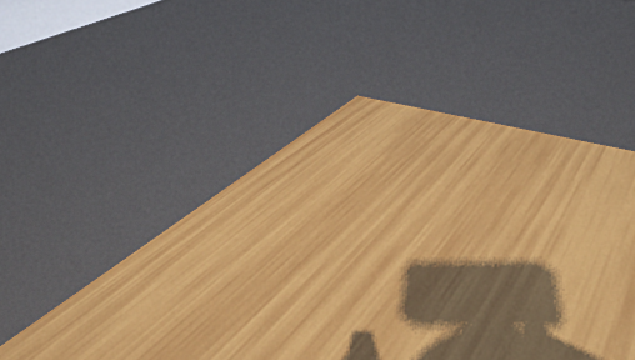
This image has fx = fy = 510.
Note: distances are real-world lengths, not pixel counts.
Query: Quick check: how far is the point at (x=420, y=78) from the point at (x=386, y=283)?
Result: 106.9 inches
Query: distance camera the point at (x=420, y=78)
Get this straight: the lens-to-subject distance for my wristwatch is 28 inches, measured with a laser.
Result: 112.1 inches
